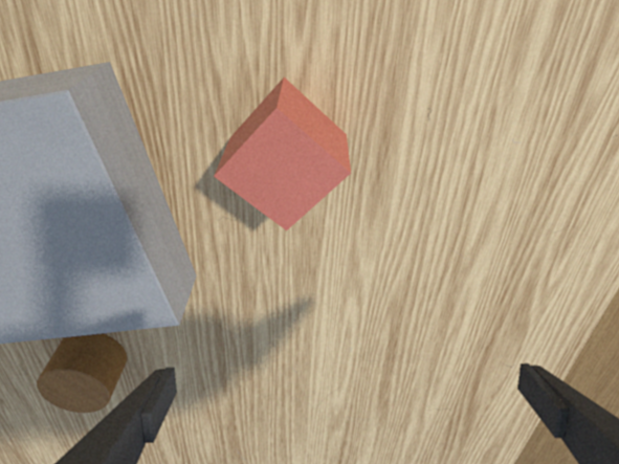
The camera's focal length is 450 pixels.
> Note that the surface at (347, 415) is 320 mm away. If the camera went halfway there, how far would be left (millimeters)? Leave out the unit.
160
